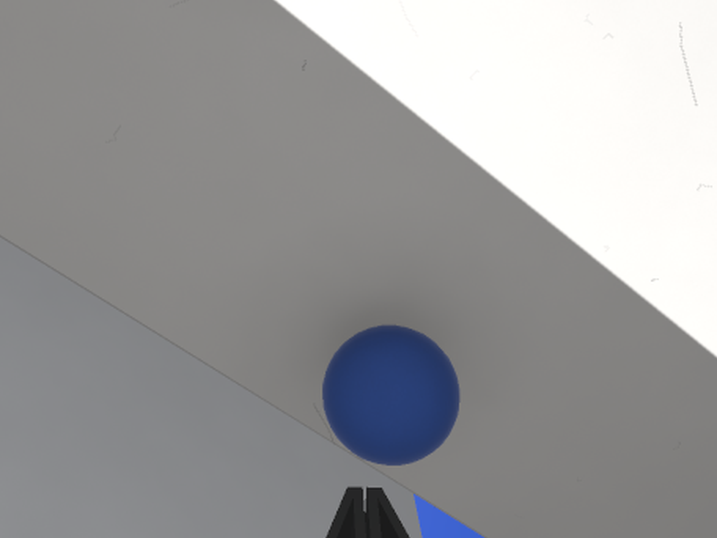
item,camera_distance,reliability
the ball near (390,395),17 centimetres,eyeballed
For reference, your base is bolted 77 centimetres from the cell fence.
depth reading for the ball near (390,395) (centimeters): 20.7
